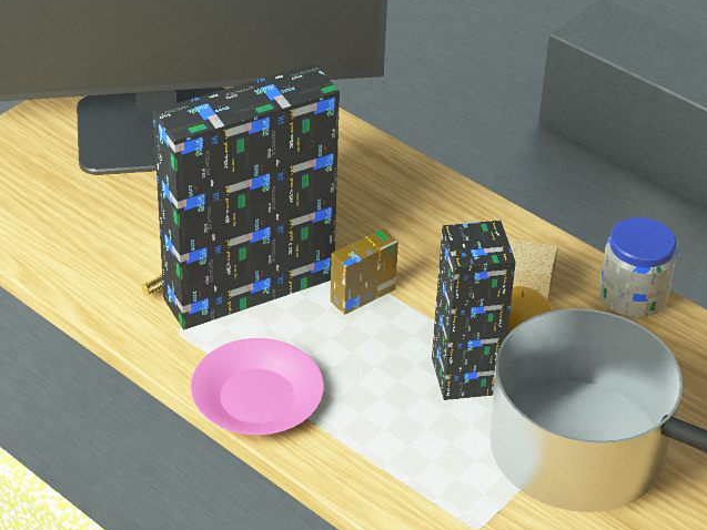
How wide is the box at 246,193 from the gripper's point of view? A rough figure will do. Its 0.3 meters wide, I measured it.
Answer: 0.3 meters.
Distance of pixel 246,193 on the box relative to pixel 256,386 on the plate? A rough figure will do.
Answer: ~0.3 meters.
